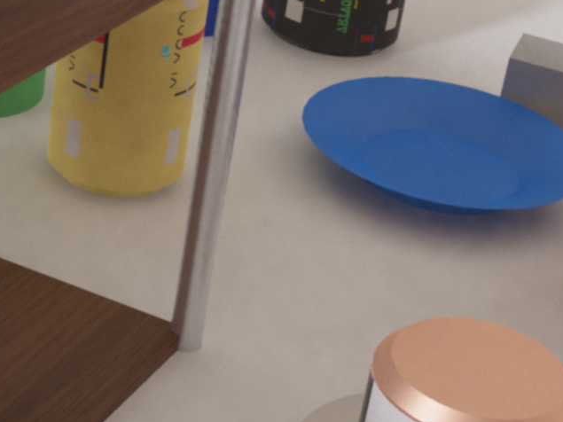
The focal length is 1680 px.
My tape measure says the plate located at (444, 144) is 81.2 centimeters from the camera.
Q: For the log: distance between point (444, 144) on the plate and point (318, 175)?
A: 7.6 centimeters.
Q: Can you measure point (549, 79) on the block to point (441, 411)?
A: 46.9 centimeters.
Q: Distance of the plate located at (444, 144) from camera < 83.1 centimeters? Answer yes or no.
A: Yes.
